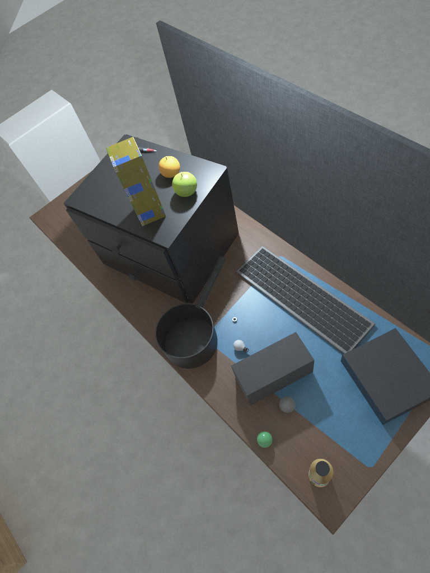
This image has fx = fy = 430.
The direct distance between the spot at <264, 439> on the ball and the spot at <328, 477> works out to 7.6 in.
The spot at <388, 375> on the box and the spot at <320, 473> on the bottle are 13.2 in apart.
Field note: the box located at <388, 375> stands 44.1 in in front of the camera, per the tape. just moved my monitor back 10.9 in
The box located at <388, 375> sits 44.1 in from the camera.
